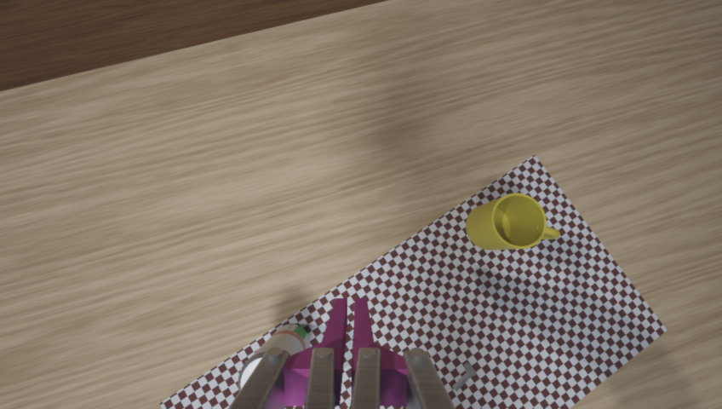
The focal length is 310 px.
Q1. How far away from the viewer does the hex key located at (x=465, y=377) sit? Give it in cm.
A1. 42 cm.

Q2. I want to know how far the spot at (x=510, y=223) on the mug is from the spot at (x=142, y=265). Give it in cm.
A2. roughly 53.6 cm

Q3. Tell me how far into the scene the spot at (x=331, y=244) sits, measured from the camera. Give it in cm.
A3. Looks like 45.1 cm.

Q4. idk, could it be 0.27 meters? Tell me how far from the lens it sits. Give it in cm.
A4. The spot at (x=331, y=244) sits about 45.1 cm away.

